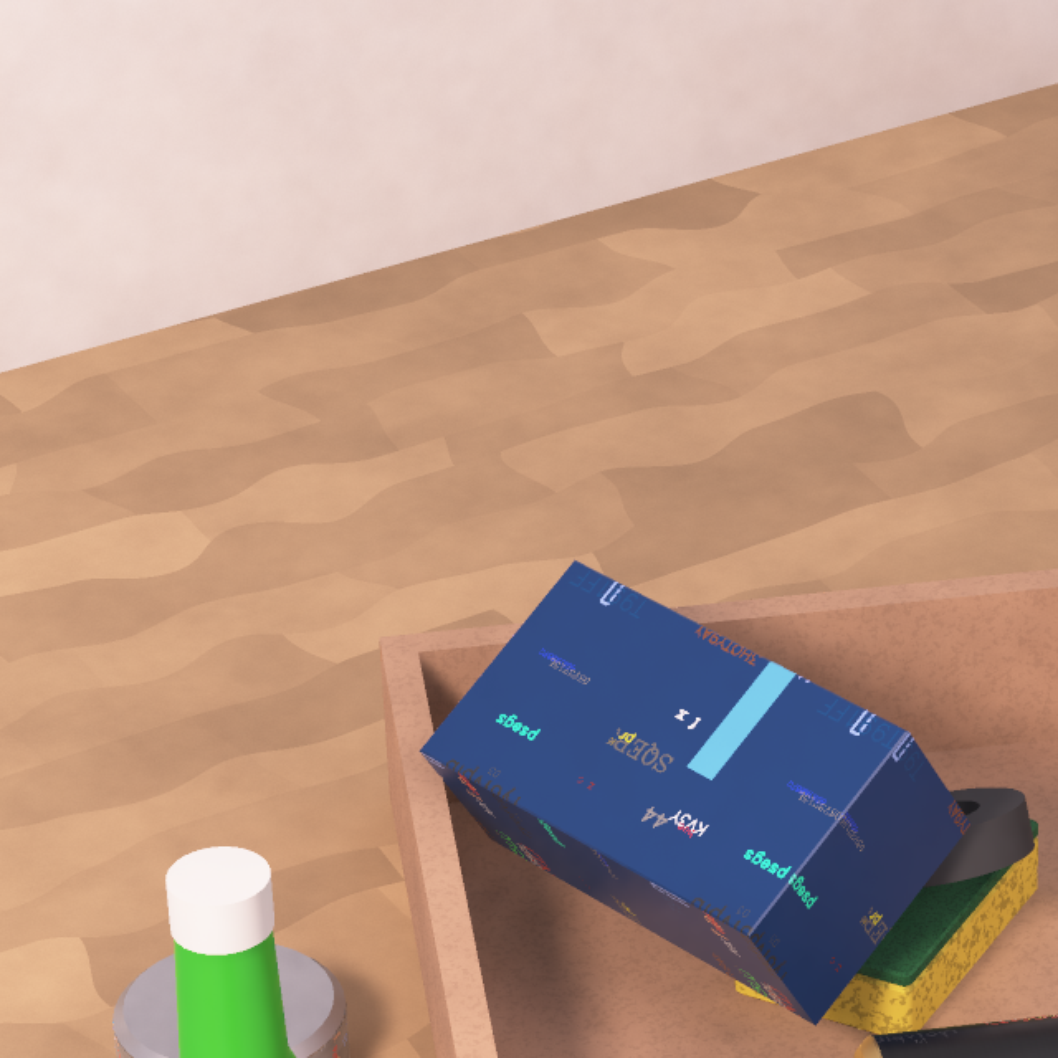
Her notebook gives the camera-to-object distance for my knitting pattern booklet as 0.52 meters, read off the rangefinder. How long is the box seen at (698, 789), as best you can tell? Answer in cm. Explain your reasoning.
Depth ≈ 187.1 cm
Edge pixels: (490, 665), (908, 905)
Size in pixels = √((908 − 490)² + (905 − 665)²) = 482 px
Focal length ≈ 5070 px
Actual size = depth × size in pixels ÷ focal length = 187.1 × 482 ÷ 5070 = 17.8 cm
